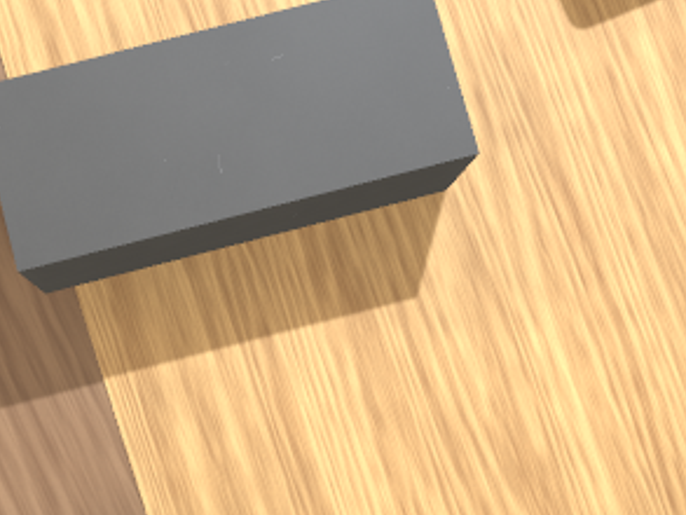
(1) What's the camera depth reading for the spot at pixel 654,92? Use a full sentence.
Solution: Relative to the camera, the spot at pixel 654,92 sits at a depth of 24.4 cm.
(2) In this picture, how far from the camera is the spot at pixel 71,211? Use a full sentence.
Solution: The range from the camera to the spot at pixel 71,211 is 19 cm.
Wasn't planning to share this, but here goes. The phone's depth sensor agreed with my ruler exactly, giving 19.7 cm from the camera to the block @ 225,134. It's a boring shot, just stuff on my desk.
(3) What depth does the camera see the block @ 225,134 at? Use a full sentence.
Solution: The z-distance from the camera to the block @ 225,134 is 19.7 cm.
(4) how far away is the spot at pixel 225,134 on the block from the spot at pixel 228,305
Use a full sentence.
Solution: The straight-line distance between the spot at pixel 225,134 on the block and the spot at pixel 228,305 is 4.4 cm.
